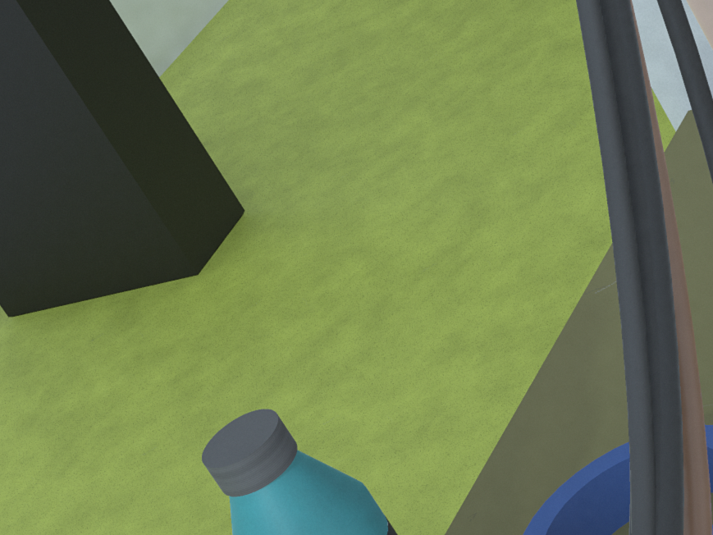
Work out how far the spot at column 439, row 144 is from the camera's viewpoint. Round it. 129 inches
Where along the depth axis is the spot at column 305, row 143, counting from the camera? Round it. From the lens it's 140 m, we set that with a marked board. That 140 m doesn't fit this picture. I'd estimate 139 inches.
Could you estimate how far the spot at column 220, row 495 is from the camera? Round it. 110 inches
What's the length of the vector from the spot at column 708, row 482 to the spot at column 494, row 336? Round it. 84 inches
